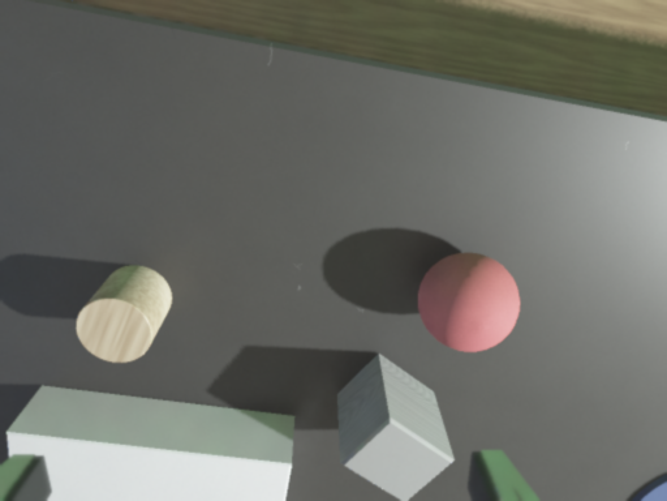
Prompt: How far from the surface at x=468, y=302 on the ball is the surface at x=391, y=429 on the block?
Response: 0.064m.

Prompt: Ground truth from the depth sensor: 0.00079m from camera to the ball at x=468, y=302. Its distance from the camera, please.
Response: It looks closer to 0.21m, so I'd double-check that 0.00079m.

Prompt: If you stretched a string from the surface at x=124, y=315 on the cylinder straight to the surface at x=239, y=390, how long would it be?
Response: 0.081m.

